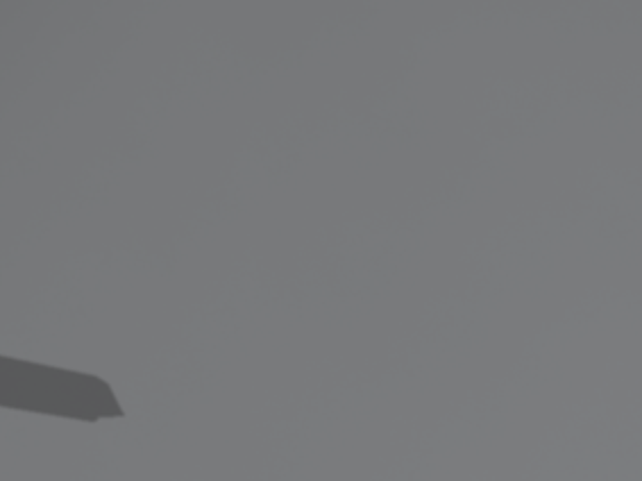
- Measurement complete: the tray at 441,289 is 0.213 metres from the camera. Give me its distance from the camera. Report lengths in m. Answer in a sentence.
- The camera is separated from the tray at 441,289 by 0.213 metres.
